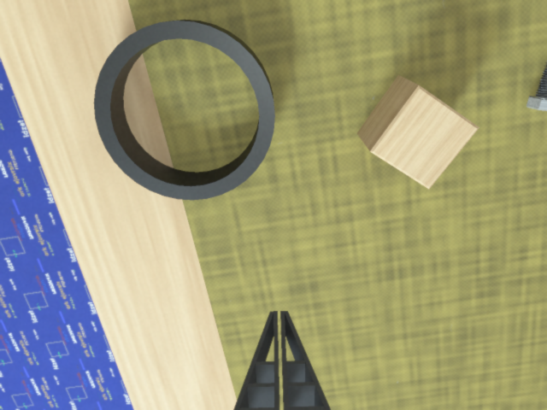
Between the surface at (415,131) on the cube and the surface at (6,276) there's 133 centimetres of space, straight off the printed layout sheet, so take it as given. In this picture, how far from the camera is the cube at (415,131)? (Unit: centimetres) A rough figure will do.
23 centimetres
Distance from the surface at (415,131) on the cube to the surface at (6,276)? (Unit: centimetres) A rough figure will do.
133 centimetres
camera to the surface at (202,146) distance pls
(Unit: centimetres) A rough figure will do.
27 centimetres
